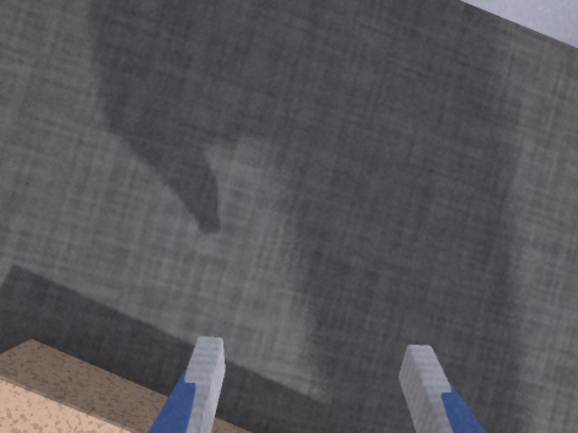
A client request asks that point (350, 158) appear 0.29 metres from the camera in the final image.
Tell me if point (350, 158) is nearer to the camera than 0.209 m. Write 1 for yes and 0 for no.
1
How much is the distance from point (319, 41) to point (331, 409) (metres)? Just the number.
0.187
